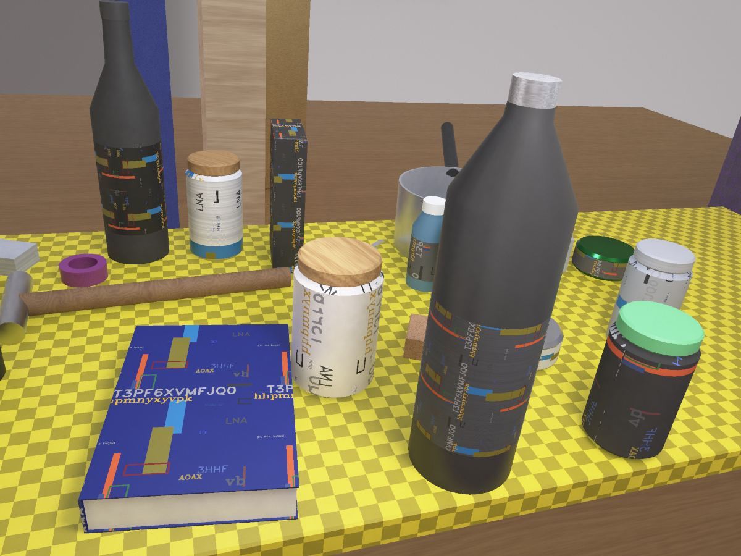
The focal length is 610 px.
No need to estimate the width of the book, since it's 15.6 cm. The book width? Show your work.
Physical size = 15.6 cm (your figure)
Answer: 15.6 cm
